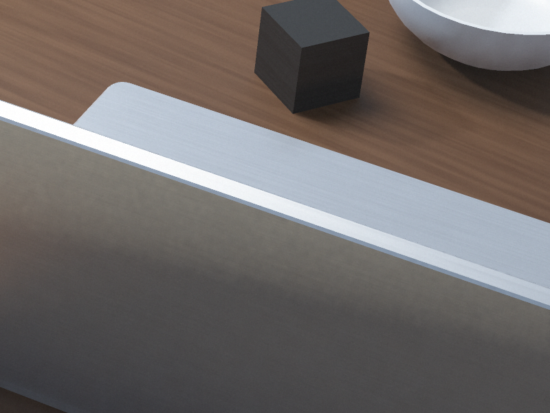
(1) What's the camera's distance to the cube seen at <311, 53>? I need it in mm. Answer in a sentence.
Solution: The cube seen at <311, 53> is at a depth of 1086 mm.
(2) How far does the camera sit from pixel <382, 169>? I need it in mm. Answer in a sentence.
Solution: The depth of pixel <382, 169> is 1053 mm.
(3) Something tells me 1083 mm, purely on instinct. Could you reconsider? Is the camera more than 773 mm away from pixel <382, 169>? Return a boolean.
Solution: true
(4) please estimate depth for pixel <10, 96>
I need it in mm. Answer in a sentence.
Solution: Along the camera's viewing axis, pixel <10, 96> is 1091 mm out.
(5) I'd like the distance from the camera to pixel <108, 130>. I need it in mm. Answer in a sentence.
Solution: The z-distance from the camera to pixel <108, 130> is 1055 mm.
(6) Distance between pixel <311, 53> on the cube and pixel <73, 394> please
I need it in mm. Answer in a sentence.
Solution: The 3D distance between pixel <311, 53> on the cube and pixel <73, 394> comes to 284 mm.
